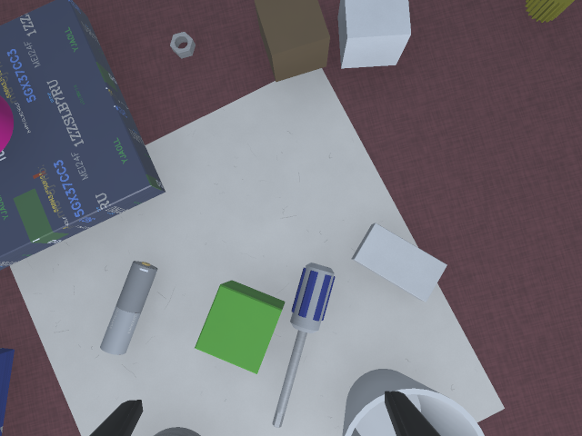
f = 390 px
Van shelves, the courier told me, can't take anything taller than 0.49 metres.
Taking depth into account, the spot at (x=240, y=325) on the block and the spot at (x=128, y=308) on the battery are 0.09 metres apart.
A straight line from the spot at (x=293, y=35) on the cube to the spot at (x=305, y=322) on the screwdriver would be 0.2 metres long.
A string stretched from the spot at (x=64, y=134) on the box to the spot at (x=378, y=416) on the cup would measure 0.3 metres.
